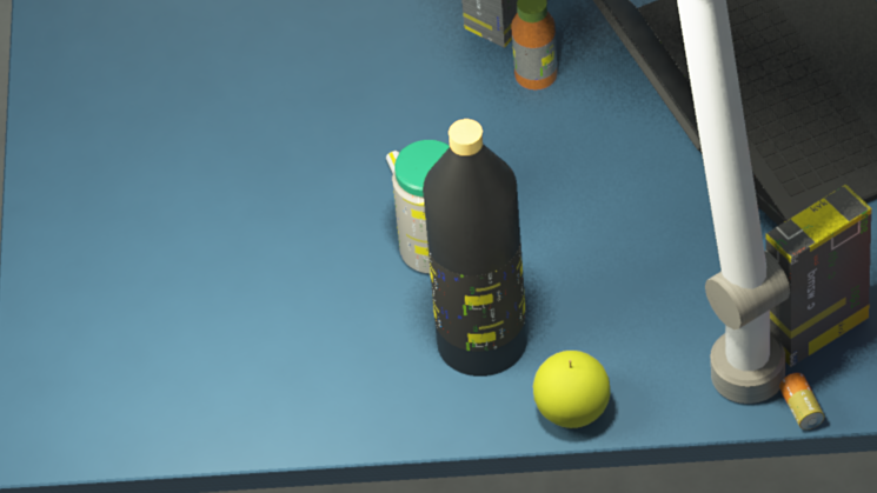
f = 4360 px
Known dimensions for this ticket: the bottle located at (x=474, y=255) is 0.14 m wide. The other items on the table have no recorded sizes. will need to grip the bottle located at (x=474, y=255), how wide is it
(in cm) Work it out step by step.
Actual span ≈ 14.0 cm (from the question)
So the width is 14.0 cm.
